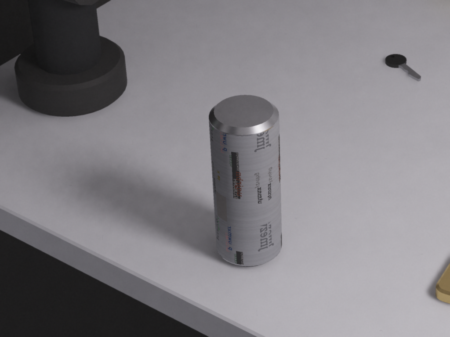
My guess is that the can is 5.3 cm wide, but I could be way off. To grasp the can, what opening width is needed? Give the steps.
Depth: about 99.8 cm
Edge pixels: (213, 182), (280, 178)
Size in pixels = sqrt((280 - 213)^2 + (182 - 178)^2) = 67 px
Focal length: about 1300 px
Physical size = depth * size in pixels / focal length = 99.8 * 67 / 1300 = 5.1 cm
